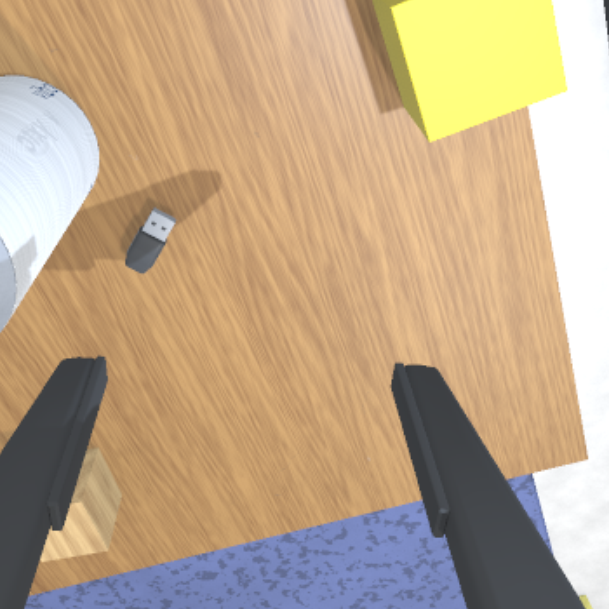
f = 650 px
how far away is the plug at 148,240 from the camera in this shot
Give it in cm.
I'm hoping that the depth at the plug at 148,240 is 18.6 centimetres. About 30.2 centimetres.
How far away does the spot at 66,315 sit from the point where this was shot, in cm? About 33.3 centimetres.
